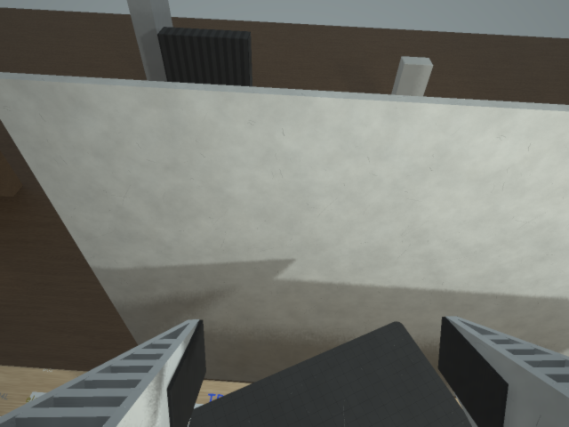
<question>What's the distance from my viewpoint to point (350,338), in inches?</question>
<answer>41.7</answer>
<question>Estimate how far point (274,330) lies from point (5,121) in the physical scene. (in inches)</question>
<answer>31.6</answer>
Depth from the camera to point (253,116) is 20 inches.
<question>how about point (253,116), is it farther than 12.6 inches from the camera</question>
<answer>Yes</answer>
